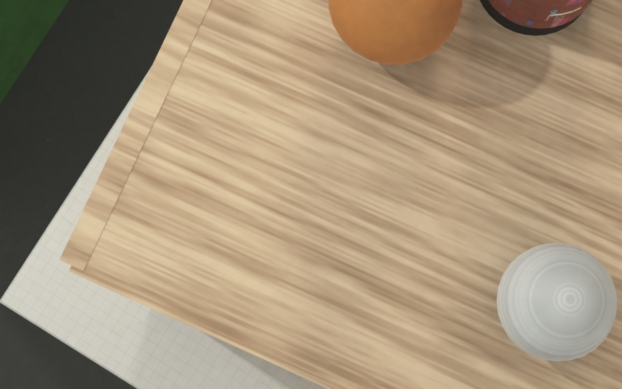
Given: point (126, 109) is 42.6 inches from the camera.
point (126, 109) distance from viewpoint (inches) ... 42.6
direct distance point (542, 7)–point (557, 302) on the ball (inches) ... 6.2
